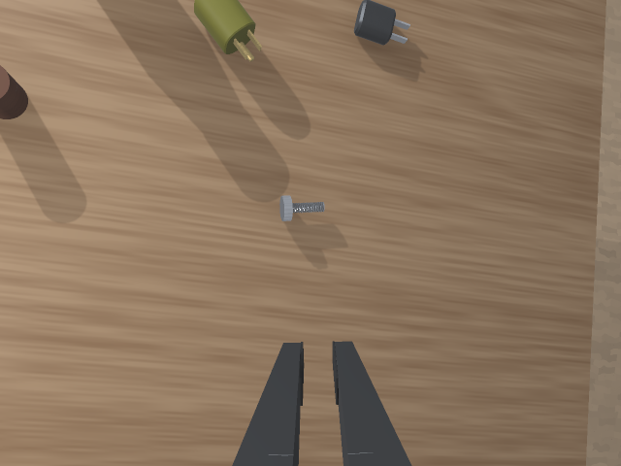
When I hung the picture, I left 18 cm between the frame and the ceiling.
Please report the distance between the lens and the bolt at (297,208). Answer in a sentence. That's 34.4 cm.
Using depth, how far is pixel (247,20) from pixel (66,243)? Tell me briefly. Roughly 20.1 cm.
